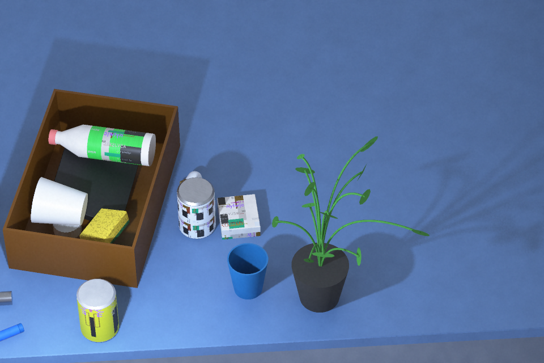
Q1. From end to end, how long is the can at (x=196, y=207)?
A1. Around 12 centimeters long.

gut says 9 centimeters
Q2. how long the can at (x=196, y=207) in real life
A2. 12 centimeters or so.

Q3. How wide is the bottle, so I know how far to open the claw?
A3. About 6 centimeters across.

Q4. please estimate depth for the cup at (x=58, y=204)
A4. Depth: 384 centimeters.

